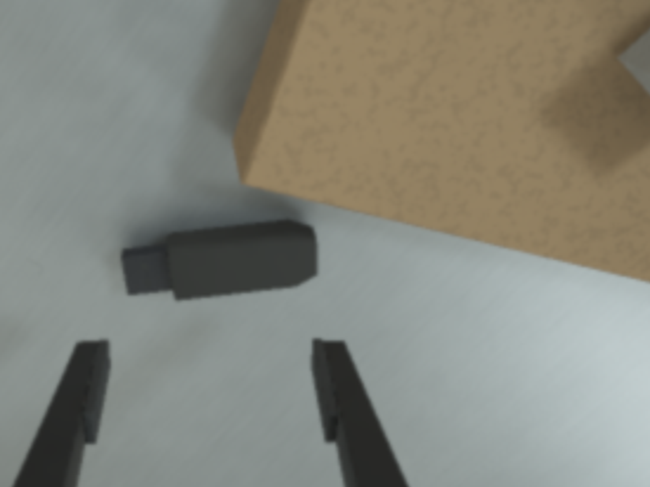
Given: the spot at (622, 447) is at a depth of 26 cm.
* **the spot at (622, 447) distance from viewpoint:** 26 cm.
